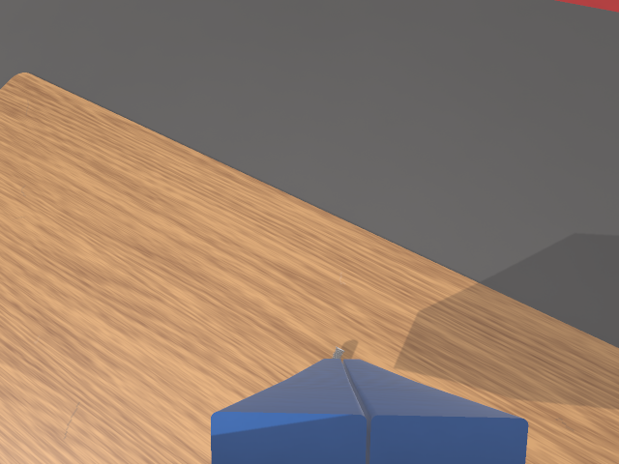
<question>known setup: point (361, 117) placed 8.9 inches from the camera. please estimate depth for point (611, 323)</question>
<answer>6.7 inches</answer>
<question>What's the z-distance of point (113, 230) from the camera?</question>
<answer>8.4 inches</answer>
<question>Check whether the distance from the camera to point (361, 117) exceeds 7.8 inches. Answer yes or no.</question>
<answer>Yes</answer>
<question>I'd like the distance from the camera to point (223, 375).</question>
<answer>7 inches</answer>
